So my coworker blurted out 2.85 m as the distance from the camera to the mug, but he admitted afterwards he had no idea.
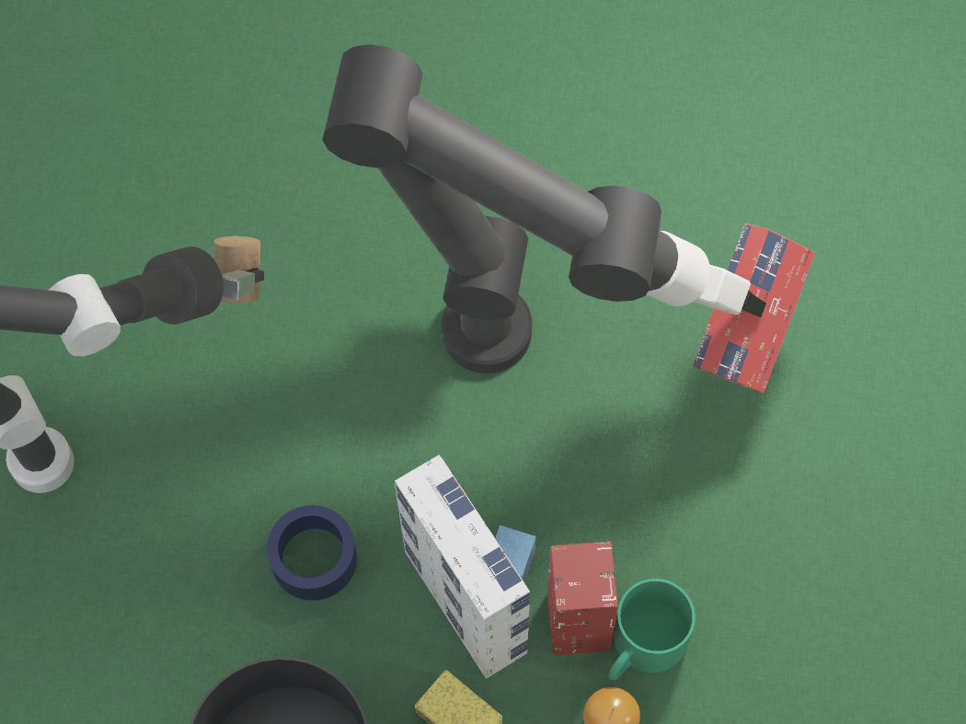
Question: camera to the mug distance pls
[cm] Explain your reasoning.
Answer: Real size ≈ 8.8 cm
Edges: (615, 627), (690, 635)
Apparent size = √((690 − 615)² + (635 − 627)²) = 75 px
Focal length ≈ 1930 px
Distance from the camera = focal length × real size ÷ apparent size = 1930 × 8.8 ÷ 75 = 226.5 cm
